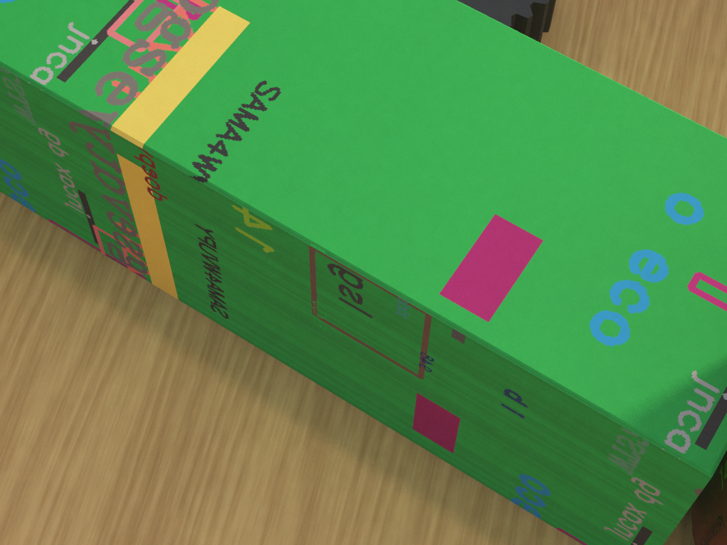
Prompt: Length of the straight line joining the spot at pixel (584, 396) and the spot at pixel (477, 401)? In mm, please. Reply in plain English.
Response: Straight-line distance, the spot at pixel (584, 396) to the spot at pixel (477, 401): 34 mm.

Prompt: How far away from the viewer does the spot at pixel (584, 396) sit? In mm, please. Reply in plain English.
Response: The depth of the spot at pixel (584, 396) is 260 mm.

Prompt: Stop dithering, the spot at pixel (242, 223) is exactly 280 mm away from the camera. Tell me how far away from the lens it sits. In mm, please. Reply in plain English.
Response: The spot at pixel (242, 223) sits 280 mm from the camera.

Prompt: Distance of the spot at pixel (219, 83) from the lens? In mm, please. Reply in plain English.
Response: The z-distance from the camera to the spot at pixel (219, 83) is 287 mm.

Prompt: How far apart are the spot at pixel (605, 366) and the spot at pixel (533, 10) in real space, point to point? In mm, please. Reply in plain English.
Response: As the crow flies, the spot at pixel (605, 366) to the spot at pixel (533, 10) is 142 mm.

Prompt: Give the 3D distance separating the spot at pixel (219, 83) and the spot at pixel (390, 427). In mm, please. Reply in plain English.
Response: The direct distance between the spot at pixel (219, 83) and the spot at pixel (390, 427) works out to 95 mm.

